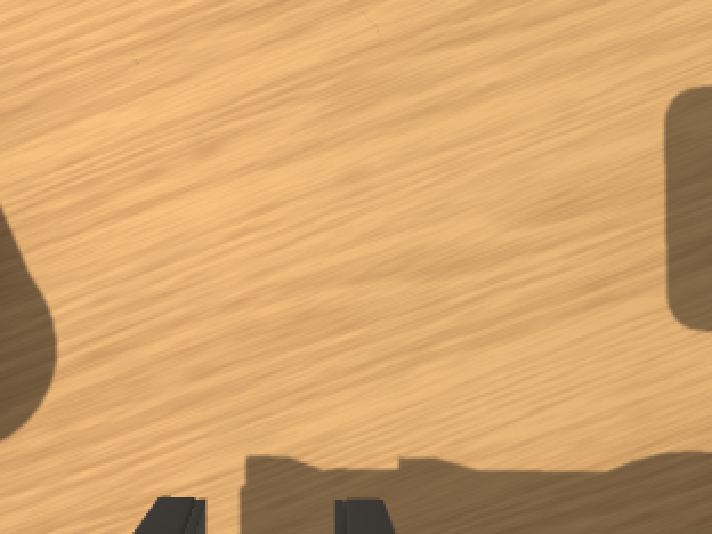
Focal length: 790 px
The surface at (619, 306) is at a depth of 170 millimeters.
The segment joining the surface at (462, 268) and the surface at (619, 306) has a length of 35 millimeters.
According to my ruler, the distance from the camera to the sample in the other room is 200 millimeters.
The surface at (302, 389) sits 171 millimeters from the camera.
